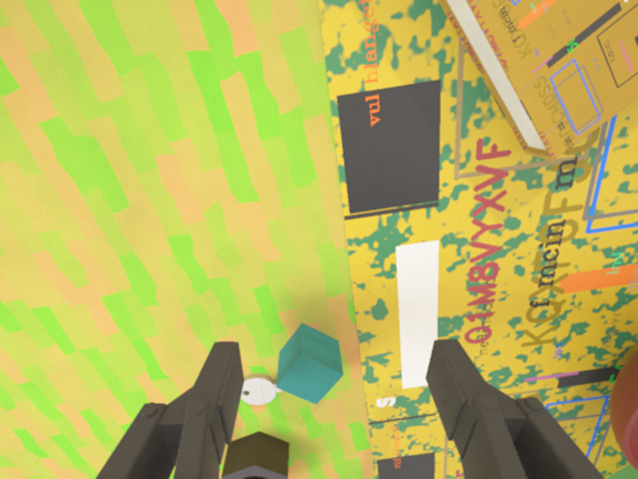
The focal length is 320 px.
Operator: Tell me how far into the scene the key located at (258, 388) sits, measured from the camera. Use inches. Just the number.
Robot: 7
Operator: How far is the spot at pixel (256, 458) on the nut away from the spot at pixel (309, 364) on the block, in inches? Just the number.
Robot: 3.3
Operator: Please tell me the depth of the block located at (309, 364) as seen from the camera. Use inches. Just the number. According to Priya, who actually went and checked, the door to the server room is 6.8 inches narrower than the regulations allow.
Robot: 5.8
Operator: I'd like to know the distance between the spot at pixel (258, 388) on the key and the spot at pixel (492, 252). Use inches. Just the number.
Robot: 5.6
